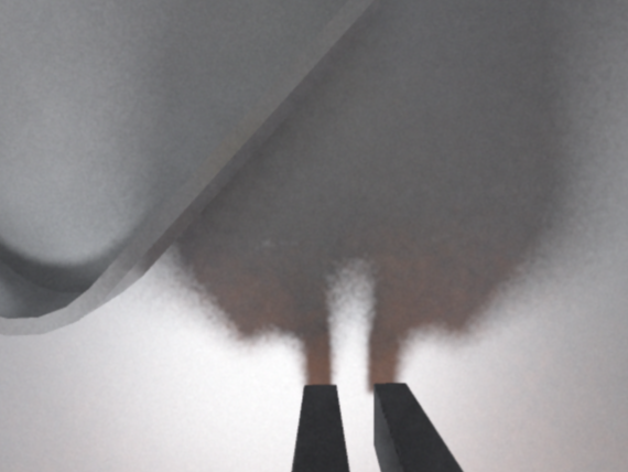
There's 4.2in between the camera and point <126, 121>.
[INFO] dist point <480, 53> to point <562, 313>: 2.5in
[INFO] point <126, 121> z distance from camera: 4.2in
